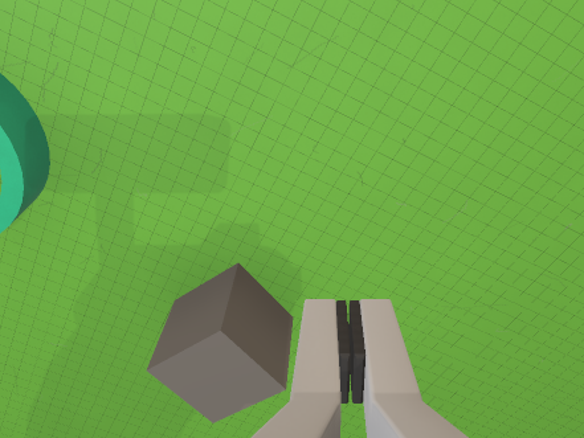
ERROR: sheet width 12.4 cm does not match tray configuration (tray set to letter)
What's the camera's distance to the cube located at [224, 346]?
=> about 23.7 cm
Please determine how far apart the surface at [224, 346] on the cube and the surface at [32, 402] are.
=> about 20.3 cm
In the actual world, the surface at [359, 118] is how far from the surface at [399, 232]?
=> about 6.7 cm
